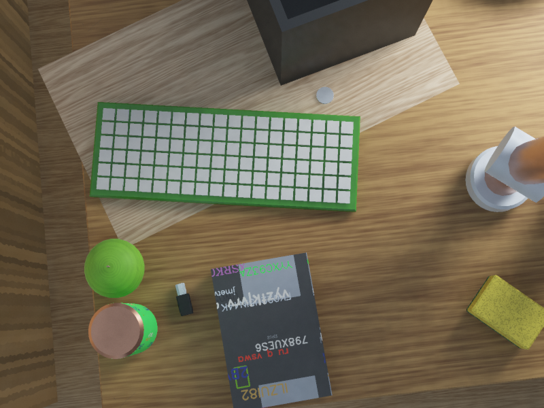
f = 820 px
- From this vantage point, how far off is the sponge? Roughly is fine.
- about 106 cm
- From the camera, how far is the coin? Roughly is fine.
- about 113 cm
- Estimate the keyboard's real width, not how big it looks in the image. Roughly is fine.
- about 13 cm
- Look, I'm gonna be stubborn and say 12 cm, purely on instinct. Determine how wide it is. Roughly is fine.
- about 13 cm
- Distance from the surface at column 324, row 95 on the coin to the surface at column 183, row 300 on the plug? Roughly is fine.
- about 34 cm
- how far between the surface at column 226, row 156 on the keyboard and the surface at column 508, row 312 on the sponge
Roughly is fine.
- about 42 cm
